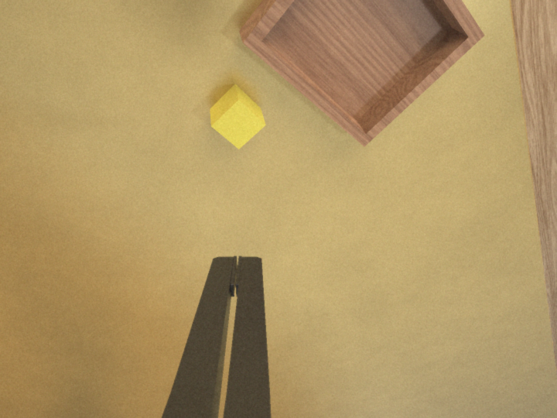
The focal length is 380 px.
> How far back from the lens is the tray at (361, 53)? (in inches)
roughly 9 inches
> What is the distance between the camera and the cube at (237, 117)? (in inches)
roughly 9 inches
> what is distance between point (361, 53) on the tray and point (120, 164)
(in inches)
roughly 7 inches
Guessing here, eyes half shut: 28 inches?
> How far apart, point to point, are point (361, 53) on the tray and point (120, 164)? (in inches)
roughly 7 inches
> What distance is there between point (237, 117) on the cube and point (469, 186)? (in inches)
roughly 8 inches
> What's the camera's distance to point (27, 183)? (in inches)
roughly 10 inches
